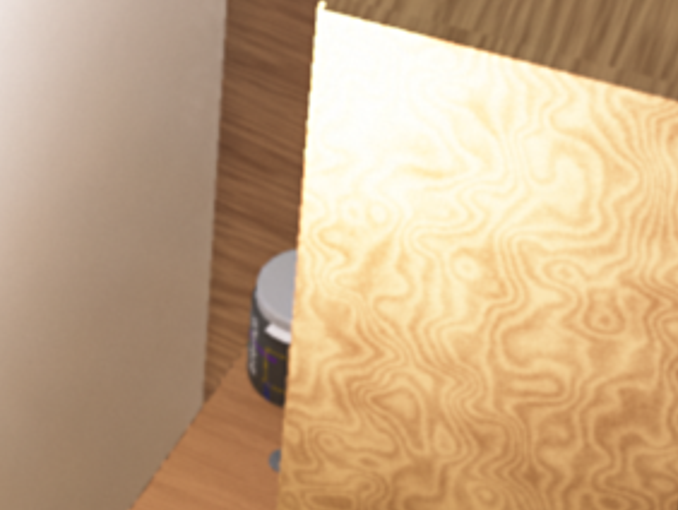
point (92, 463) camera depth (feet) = 10.7
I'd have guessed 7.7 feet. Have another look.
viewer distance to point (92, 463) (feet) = 10.7
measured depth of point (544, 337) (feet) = 8
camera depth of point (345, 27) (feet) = 7.5
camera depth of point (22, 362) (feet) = 9.8
